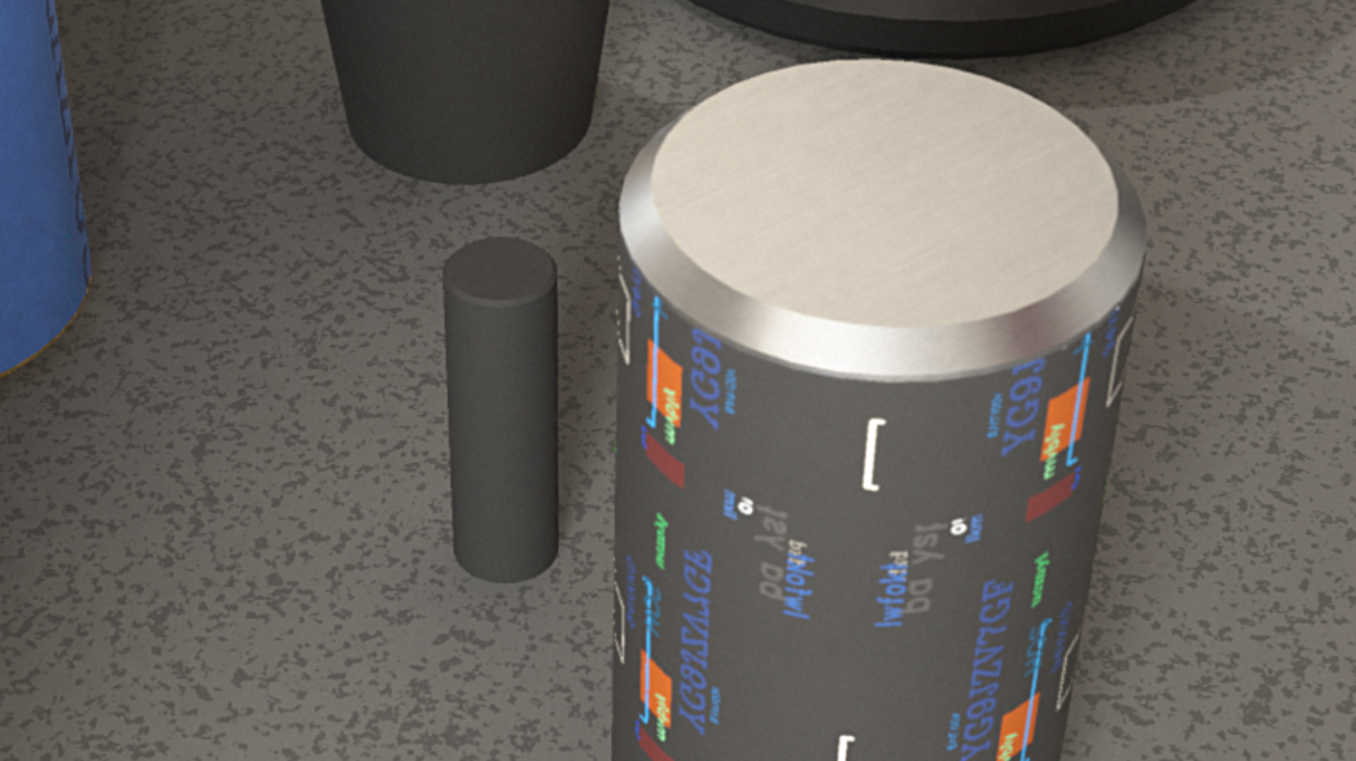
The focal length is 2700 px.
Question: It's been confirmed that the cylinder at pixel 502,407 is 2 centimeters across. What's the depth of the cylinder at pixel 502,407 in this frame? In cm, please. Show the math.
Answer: Physical span ≈ 2.0 cm (your figure)
Edges: (448, 410), (558, 409)
Span in the image = √((558 - 448)² + (410 - 409)²) = 110 px
Distance = focal length · physical span / span in the image = 2700 · 2.0 / 110 = 49.1 cm
